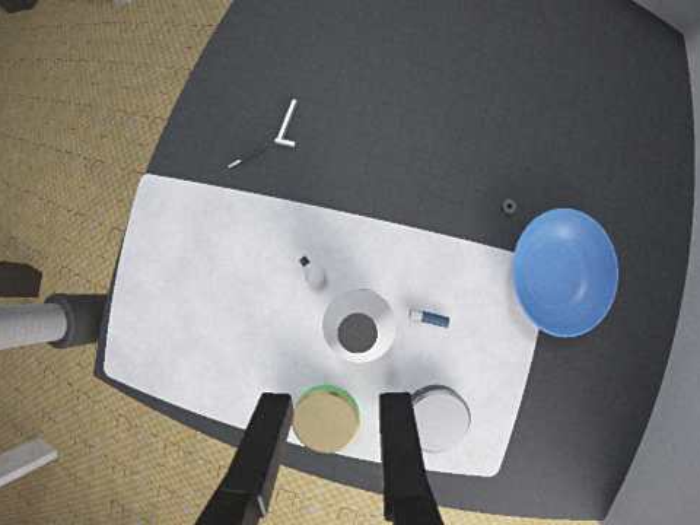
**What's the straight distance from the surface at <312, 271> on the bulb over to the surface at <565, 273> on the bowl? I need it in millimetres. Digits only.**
338

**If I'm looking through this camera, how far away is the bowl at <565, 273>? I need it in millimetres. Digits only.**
447

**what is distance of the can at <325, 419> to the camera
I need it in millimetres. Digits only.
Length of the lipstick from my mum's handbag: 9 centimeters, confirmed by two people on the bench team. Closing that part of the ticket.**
418

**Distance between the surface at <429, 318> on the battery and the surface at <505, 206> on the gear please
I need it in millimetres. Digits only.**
179

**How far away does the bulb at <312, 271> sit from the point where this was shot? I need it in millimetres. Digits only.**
440

